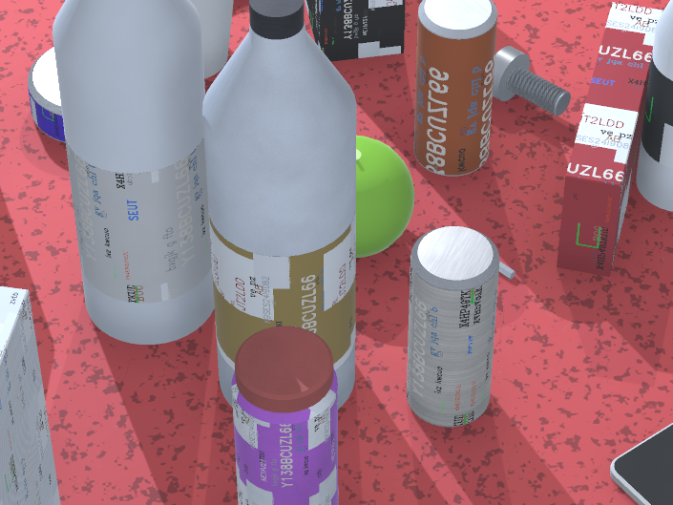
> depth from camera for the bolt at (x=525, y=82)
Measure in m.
1.6 m
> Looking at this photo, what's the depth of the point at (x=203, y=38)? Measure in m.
1.61 m
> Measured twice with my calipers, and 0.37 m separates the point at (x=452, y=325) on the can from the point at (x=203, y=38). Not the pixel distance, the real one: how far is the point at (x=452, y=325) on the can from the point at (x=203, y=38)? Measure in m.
0.37 m
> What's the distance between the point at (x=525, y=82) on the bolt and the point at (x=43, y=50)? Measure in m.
0.36 m
